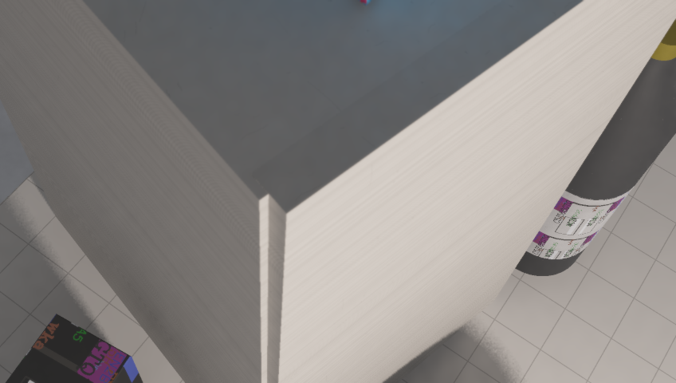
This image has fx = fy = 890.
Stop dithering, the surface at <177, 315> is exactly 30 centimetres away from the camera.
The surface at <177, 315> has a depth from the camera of 30 centimetres.
